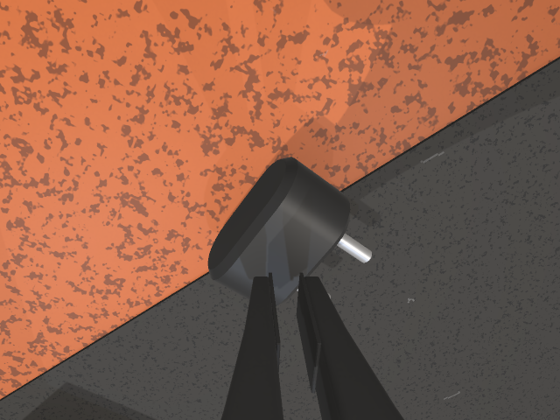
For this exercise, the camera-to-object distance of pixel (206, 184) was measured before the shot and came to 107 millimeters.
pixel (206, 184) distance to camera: 107 millimeters
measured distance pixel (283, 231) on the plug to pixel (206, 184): 33 millimeters
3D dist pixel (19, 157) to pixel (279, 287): 83 millimeters
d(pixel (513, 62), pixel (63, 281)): 155 millimeters
